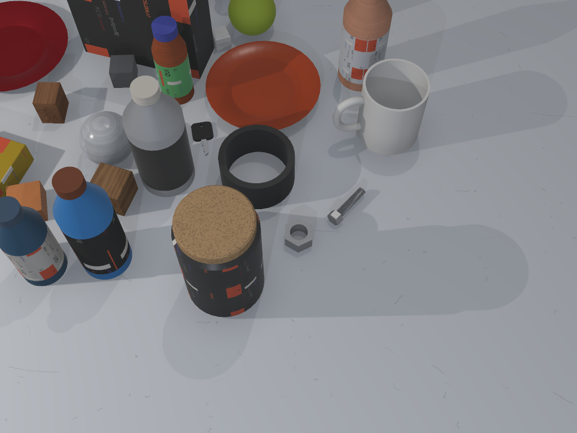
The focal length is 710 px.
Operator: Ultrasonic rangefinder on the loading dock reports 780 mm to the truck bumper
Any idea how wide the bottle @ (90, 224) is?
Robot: 56 mm
